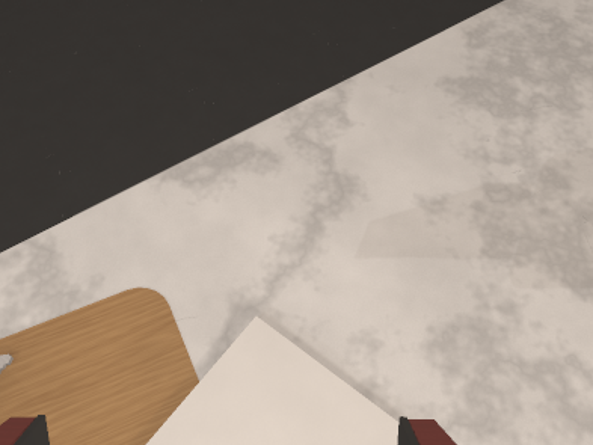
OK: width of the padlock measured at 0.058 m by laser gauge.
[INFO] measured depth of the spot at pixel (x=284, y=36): 1.457 m.
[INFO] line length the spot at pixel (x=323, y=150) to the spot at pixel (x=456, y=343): 0.141 m.
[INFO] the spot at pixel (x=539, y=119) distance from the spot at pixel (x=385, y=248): 0.146 m.
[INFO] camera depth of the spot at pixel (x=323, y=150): 0.321 m.
